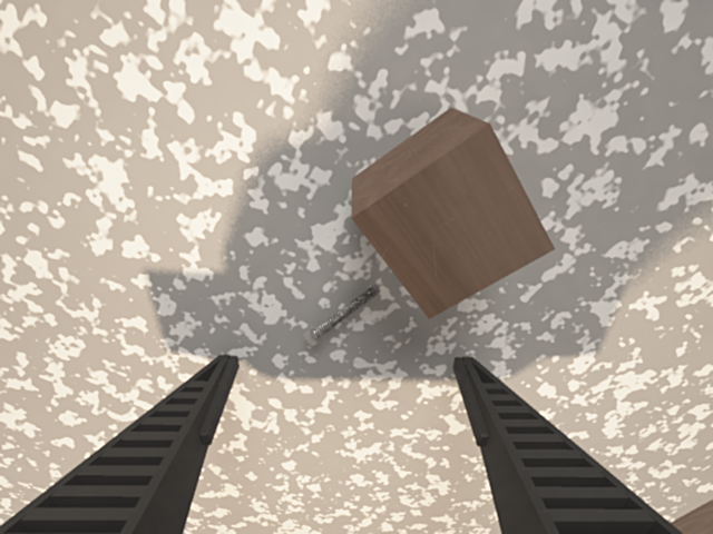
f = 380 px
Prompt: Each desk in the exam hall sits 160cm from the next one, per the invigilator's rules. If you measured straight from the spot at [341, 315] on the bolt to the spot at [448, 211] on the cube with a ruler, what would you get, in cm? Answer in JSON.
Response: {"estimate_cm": 5.1}

